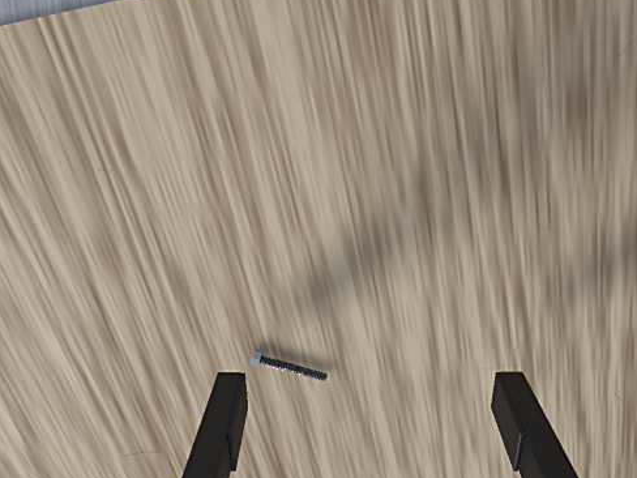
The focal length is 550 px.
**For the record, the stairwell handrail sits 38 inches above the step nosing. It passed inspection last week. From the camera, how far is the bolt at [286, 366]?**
~7.3 inches

